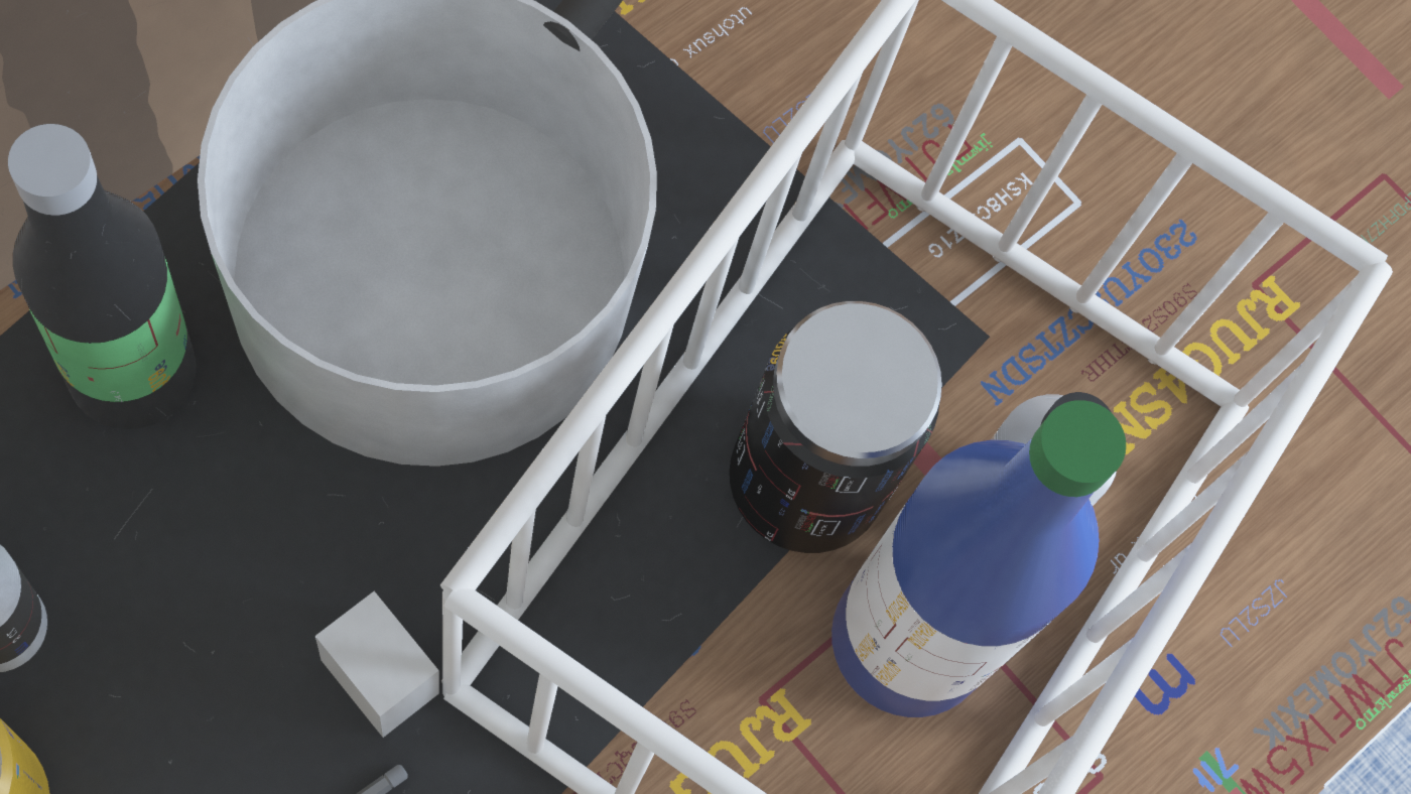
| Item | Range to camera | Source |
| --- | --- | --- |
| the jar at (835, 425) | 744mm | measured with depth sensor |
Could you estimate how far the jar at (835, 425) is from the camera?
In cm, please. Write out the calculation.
Distance from the camera ≈ 74.4 cm (your figure)
No estimate is needed, so the answer is 74.4 cm.
